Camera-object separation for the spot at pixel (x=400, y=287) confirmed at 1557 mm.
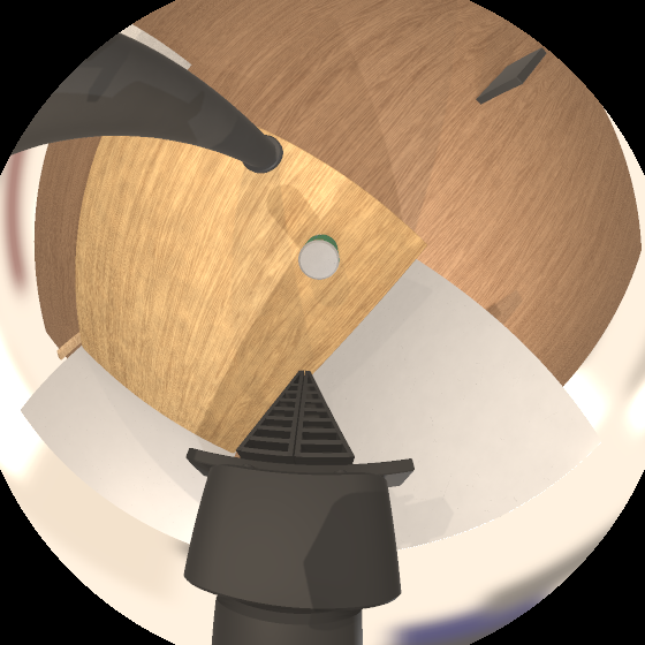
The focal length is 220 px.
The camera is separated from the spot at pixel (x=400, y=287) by 1557 mm.
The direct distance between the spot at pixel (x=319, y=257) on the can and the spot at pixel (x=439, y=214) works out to 1723 mm.
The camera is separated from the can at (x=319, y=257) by 502 mm.
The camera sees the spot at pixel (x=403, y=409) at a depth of 891 mm.
